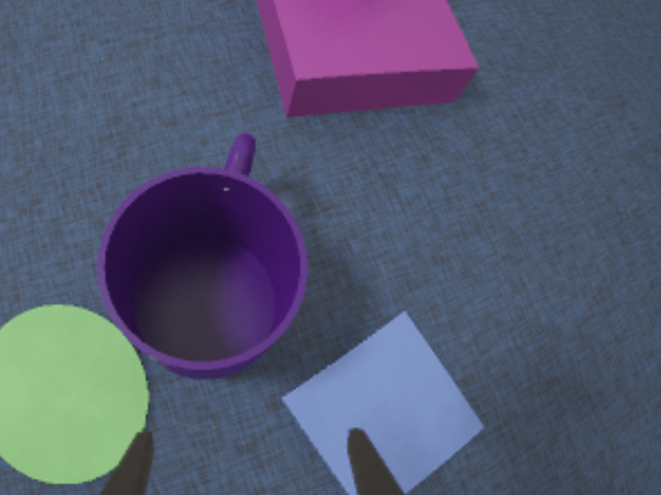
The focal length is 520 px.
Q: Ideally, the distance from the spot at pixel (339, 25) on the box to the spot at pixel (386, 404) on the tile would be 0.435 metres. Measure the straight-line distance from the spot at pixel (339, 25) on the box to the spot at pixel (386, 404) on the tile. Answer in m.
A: 0.227
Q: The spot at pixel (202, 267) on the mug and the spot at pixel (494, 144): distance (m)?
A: 0.22
